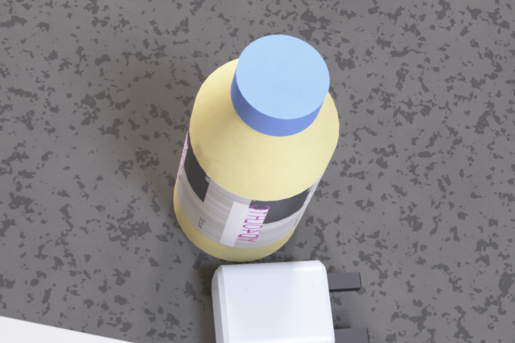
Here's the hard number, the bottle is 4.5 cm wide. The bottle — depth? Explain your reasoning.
True size = 4.5 cm (from the question)
Edge pixels: (187, 130), (326, 165)
Size in pixels = sqrt((326 - 187)^2 + (165 - 130)^2) = 143 px
Focal length: about 1240 px
Distance = focal length * true size / size in pixels = 1240 * 4.5 / 143 = 39.0 cm
